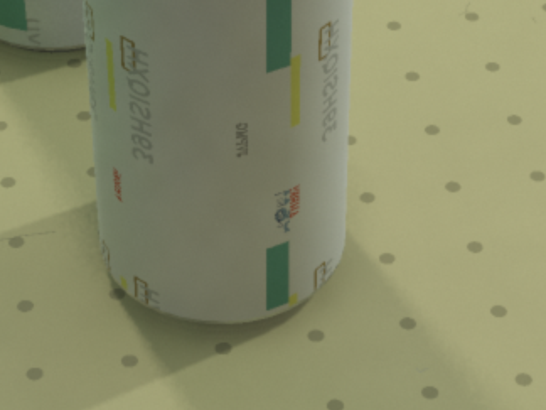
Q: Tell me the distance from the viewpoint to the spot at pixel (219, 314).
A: 0.447m
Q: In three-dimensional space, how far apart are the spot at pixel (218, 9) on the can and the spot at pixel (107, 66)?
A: 0.033m
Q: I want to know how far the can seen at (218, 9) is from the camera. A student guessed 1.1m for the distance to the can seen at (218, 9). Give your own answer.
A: 0.392m
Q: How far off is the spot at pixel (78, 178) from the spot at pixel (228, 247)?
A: 0.066m
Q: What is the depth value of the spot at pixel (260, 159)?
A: 0.419m
